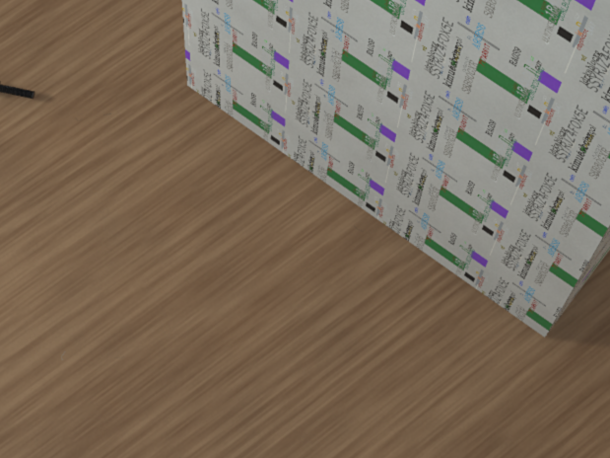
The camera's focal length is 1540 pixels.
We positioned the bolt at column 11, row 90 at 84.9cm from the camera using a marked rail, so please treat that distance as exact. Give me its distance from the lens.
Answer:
84.9cm
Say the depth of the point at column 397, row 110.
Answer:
71.5cm
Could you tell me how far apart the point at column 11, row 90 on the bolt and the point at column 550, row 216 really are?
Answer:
31.9cm
